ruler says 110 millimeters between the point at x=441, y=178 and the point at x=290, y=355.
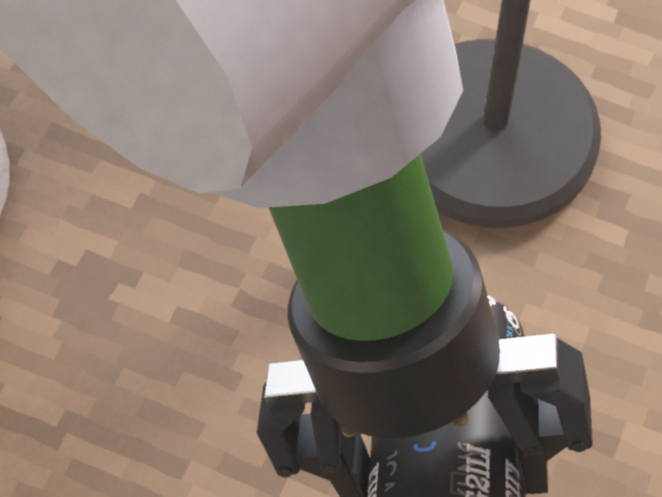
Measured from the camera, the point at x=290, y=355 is 668 millimeters away.
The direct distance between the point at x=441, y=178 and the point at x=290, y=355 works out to 110 millimeters.
